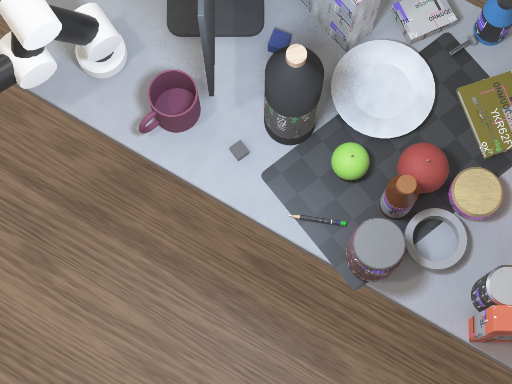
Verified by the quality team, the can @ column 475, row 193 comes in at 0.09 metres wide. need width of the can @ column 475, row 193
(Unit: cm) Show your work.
Actual size: about 9.0 cm (your figure)
Answer: 9.0 cm
